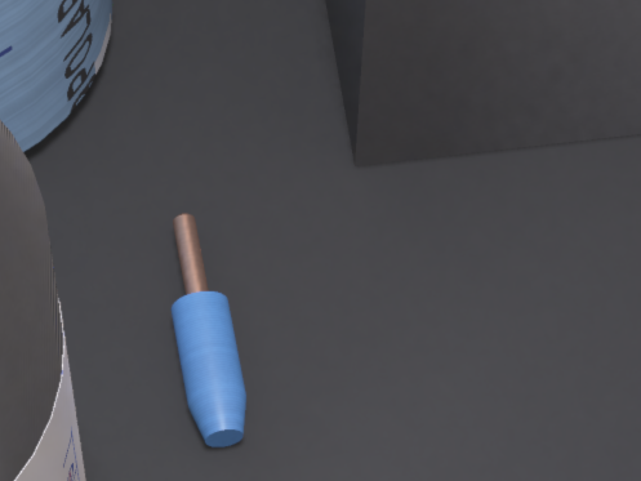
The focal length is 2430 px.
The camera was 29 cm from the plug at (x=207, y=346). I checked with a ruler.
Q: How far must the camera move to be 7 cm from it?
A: 22 cm
